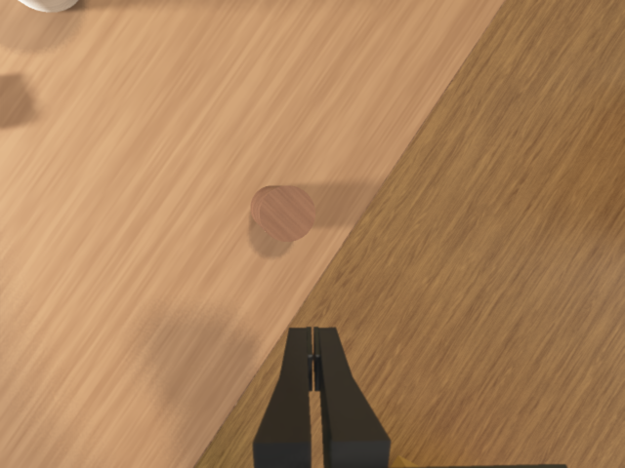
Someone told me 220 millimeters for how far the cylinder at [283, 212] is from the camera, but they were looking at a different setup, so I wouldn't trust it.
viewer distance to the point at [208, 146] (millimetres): 332
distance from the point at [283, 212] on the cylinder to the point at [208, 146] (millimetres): 107
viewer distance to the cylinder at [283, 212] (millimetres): 272
